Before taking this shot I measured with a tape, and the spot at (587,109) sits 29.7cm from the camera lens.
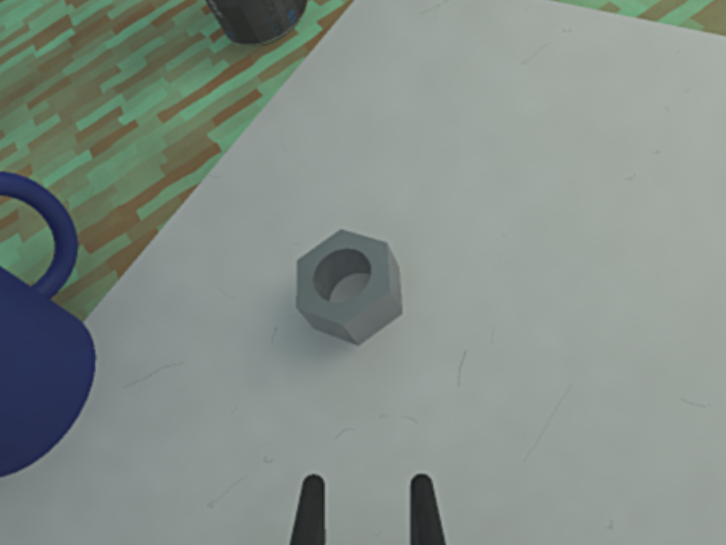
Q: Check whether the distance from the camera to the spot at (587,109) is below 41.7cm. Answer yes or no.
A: Yes
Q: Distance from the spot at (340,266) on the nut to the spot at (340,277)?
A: About 0.7cm
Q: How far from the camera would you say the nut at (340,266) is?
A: About 28.3cm
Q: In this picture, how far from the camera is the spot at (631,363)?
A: About 23.7cm
